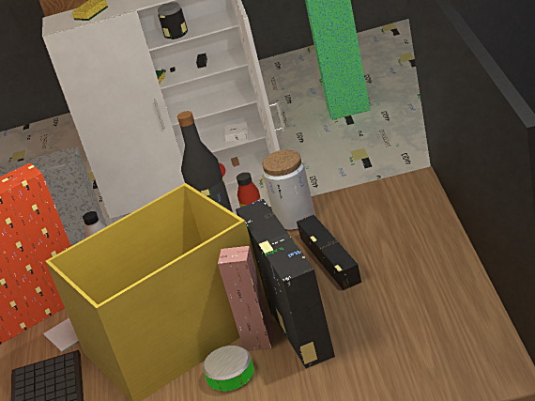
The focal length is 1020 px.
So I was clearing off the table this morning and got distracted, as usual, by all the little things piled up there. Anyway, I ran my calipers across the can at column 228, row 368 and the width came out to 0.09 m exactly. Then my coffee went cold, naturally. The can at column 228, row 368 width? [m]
0.09 m.
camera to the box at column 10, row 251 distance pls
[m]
2.09 m.
